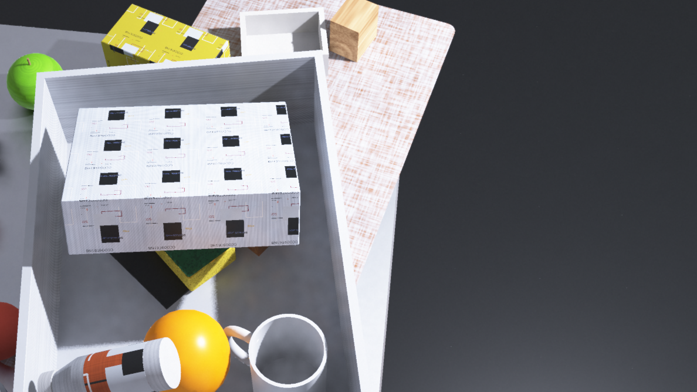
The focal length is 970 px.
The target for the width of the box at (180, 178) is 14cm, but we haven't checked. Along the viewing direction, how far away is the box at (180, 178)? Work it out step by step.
Physical span ≈ 20.8 cm
Edge pixels: (65, 181), (296, 171)
Apparent span = √((296 − 65)² + (181 − 171)²) = 231 px
Depth = focal length × physical span ÷ apparent span = 970 × 20.8 ÷ 231 = 87.3 cm
